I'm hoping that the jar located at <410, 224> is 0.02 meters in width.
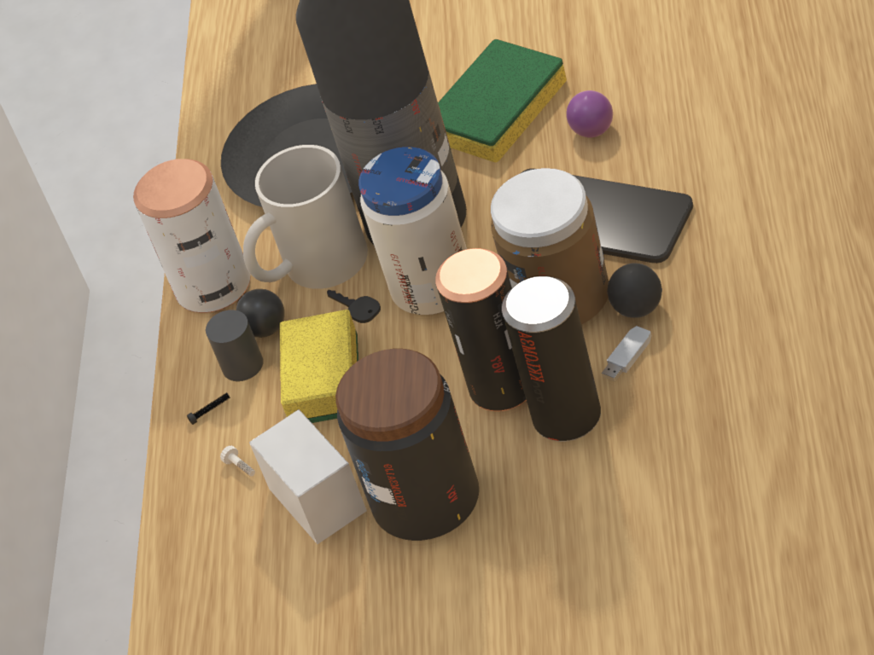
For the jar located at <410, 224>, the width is 0.07 meters.
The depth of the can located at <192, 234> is 1.73 meters.
